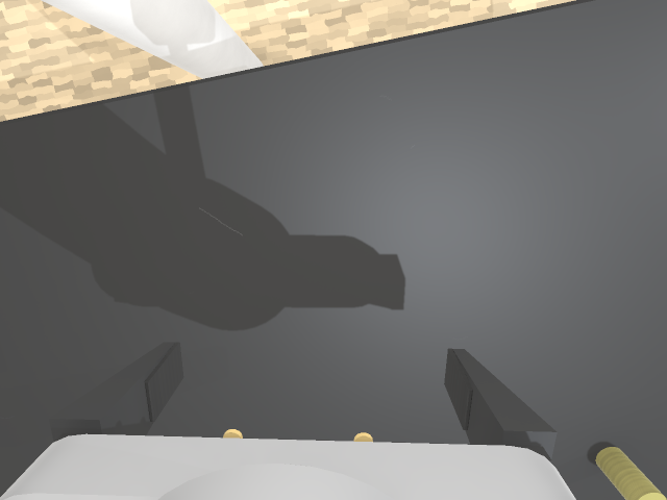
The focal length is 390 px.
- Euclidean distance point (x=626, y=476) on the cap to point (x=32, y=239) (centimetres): 33.9
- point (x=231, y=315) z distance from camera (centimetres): 20.9
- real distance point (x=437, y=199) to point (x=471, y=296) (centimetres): 5.6
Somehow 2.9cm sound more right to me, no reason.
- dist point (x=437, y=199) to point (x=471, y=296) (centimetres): 5.6
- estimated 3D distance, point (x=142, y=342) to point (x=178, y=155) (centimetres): 10.3
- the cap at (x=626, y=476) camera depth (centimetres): 21.4
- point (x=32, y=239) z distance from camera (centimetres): 19.7
